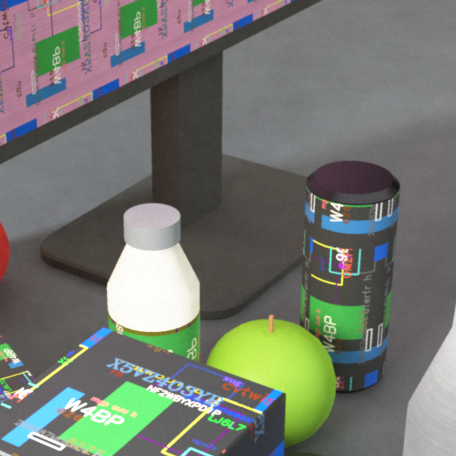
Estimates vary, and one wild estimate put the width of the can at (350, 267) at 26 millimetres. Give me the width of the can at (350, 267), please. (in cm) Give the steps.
Depth ~ 72.9 cm
Opposite edges: (301, 273), (392, 280)
Size in the image = sqrt((392 - 301)**2 + (280 - 273)**2) = 91 px
Focal length ~ 1250 px
Actual size = depth * size in the image / focal length = 72.9 * 91 / 1250 = 5.3 cm
